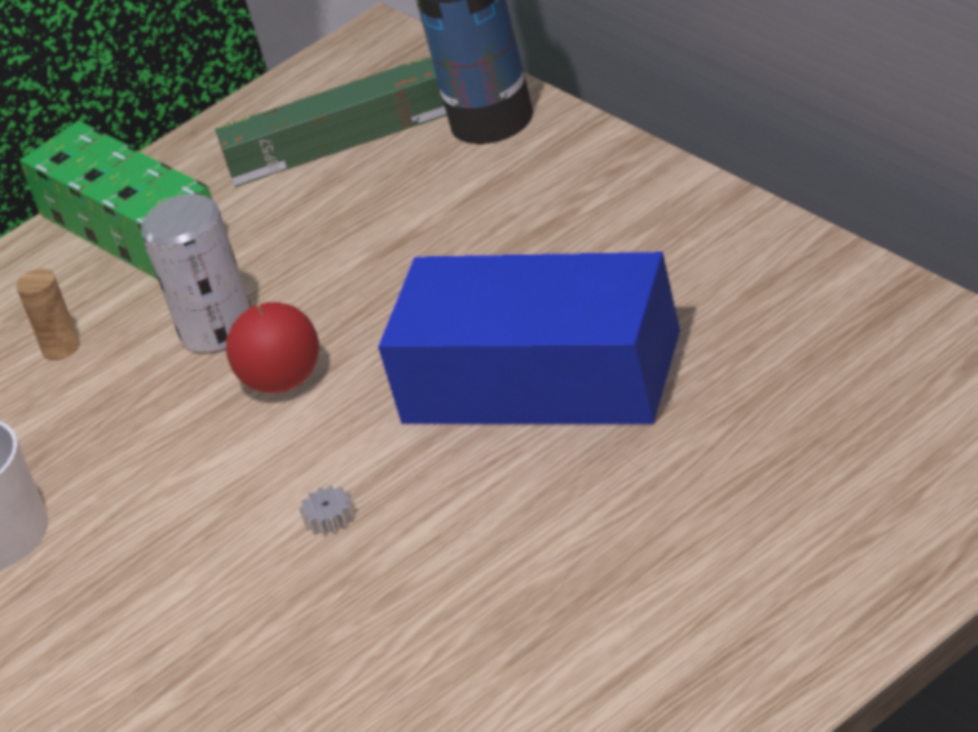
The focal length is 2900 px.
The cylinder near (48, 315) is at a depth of 2.42 m.
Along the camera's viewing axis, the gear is 2.19 m out.
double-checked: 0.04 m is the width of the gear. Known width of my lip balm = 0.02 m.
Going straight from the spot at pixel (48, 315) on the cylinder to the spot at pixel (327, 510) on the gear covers 0.36 m.
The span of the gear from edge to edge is 0.04 m.
